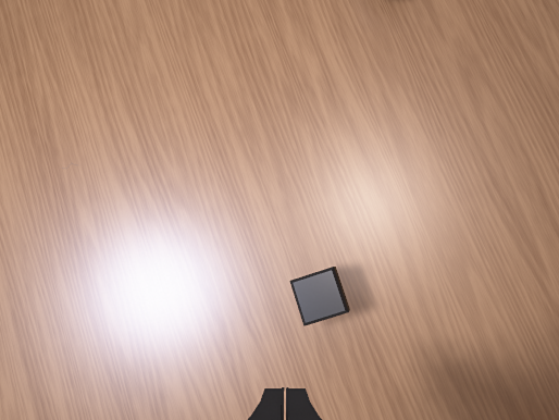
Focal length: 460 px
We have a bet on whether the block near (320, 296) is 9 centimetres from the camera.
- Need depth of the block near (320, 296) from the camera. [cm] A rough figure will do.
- I'd estimate 21 centimetres.
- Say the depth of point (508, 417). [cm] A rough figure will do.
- Close to 21 centimetres.
